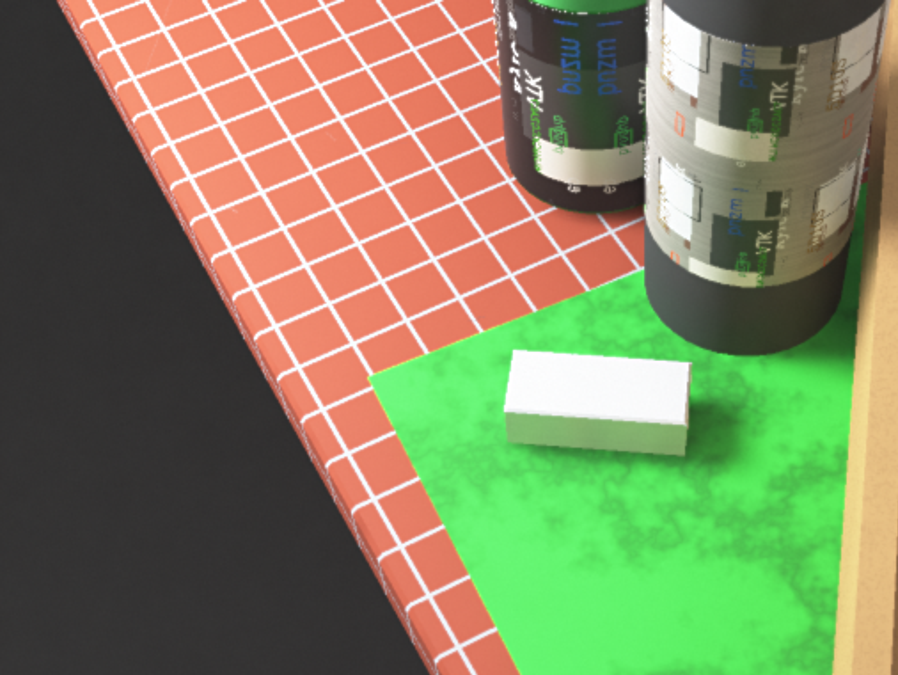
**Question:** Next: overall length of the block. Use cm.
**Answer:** 6.3 cm

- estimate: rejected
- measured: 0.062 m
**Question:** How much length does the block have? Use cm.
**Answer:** 6.2 cm

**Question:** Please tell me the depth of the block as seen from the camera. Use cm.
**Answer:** 57 cm

